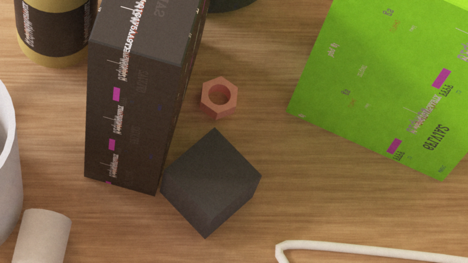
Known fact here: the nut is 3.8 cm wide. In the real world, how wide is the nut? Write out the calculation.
True size ≈ 3.8 cm (from the question)
So the width is 3.8 cm.
